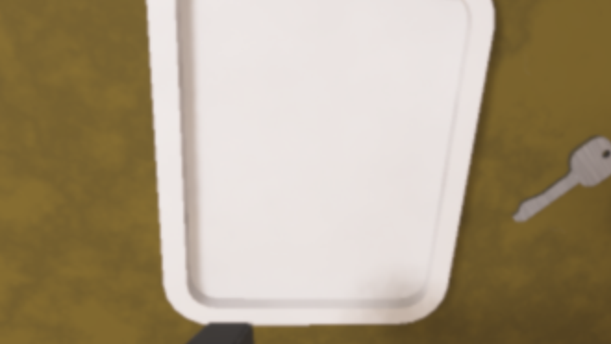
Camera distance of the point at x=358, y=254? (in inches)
8.2 inches.
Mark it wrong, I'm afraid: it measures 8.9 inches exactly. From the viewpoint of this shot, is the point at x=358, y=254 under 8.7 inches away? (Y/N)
N.
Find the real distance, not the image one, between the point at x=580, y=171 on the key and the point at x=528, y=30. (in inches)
2.8 inches.
